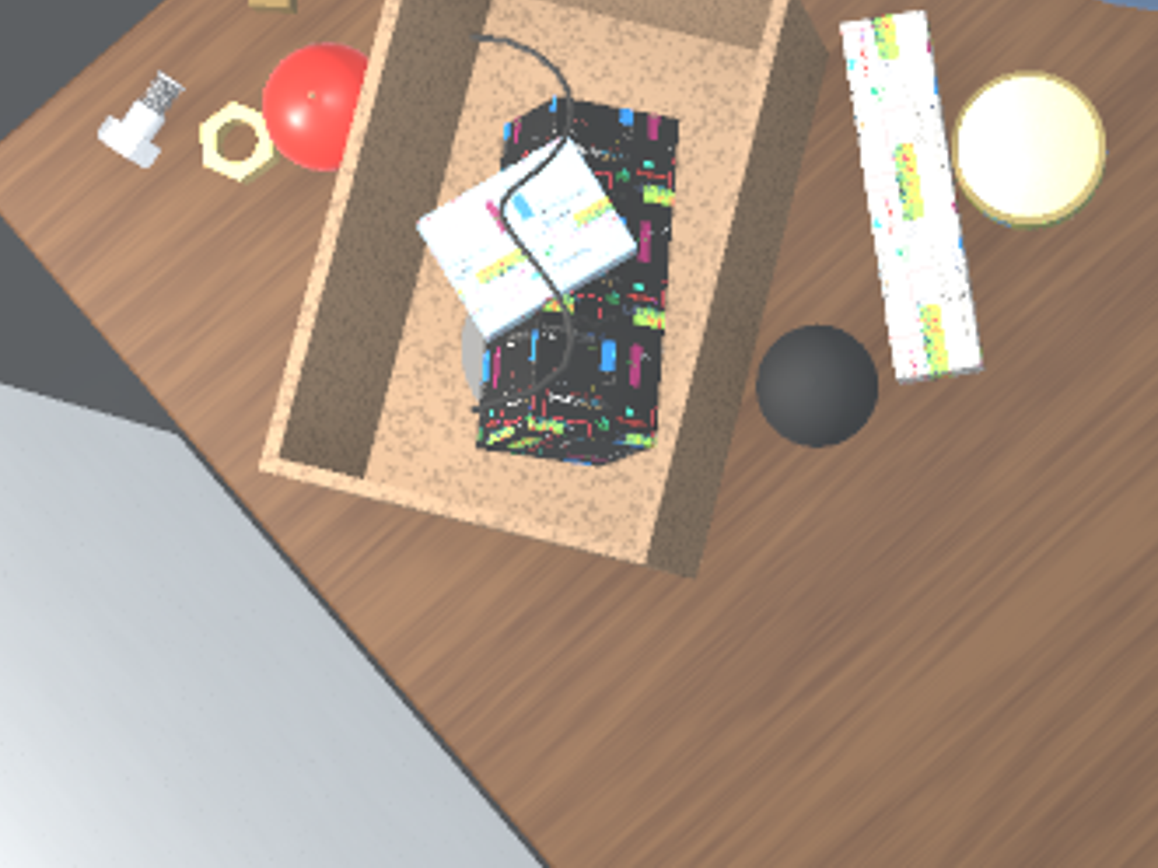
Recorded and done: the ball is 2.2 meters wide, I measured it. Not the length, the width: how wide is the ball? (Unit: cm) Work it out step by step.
2.2 meters can't be right, so I'll go by the picture.
Distance from the camera ≈ 220.8 cm
Endpoints: (757, 386), (876, 386)
Span in pixels = 876 - 757 = 119 px
Focal length ≈ 4100 px
Actual span = distance from the camera · span in pixels / focal length = 220.8 · 119 / 4100 = 6.4 cm
